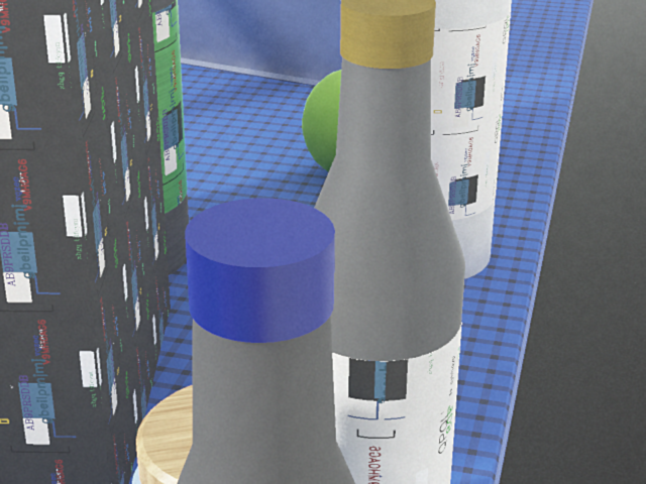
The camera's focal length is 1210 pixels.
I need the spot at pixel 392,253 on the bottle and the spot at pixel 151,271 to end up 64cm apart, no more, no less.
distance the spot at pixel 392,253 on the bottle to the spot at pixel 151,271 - 22cm
